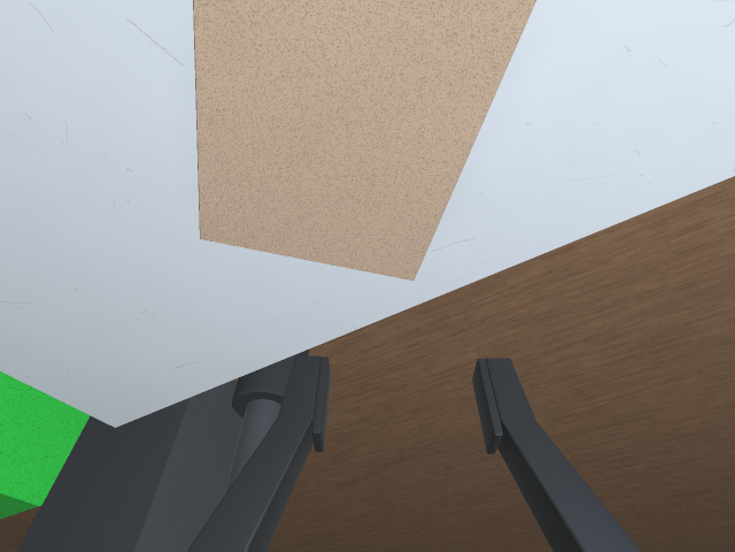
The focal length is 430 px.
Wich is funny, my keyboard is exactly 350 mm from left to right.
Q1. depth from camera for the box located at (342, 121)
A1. 275 mm

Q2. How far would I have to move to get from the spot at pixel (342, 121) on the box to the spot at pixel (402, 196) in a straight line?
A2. 69 mm

